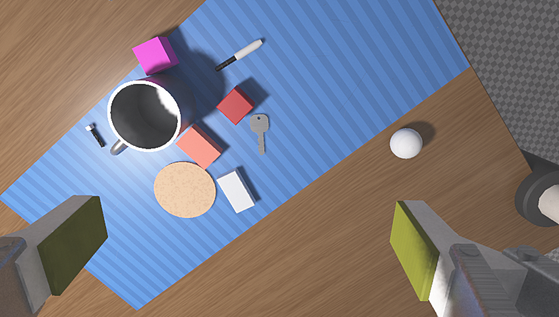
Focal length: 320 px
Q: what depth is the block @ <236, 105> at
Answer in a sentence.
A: It's 392 mm away.
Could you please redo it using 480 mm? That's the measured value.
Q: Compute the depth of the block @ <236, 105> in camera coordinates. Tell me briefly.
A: 480 mm.
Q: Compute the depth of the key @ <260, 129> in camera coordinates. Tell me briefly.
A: 529 mm.
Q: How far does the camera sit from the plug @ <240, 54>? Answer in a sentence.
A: The camera is 483 mm from the plug @ <240, 54>.
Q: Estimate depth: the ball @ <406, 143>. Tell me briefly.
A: Depth: 498 mm.
